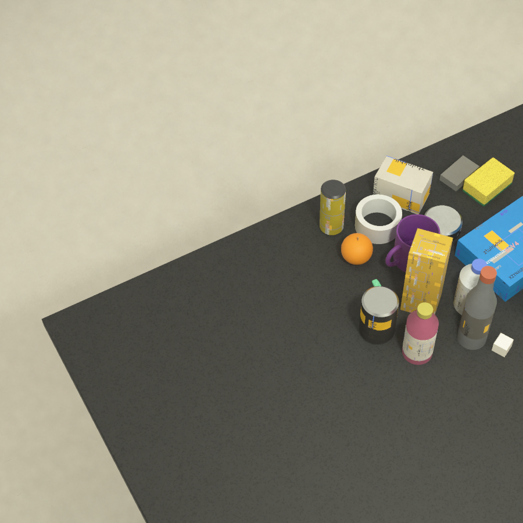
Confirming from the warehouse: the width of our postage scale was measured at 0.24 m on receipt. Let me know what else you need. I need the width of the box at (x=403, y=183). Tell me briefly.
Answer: Edge to edge, the box at (x=403, y=183) spans 0.09 m.
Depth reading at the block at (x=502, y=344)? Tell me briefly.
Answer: The block at (x=502, y=344) is at a depth of 2.11 m.
